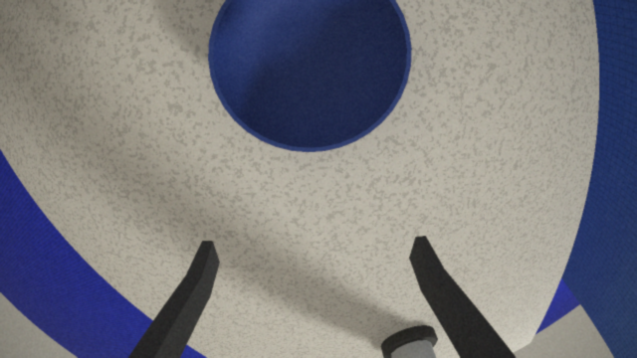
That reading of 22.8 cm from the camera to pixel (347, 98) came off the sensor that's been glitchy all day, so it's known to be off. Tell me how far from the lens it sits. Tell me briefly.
Its depth is about 18.1 cm.
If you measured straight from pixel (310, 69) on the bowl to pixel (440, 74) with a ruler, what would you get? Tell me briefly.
Roughly 9.5 cm.
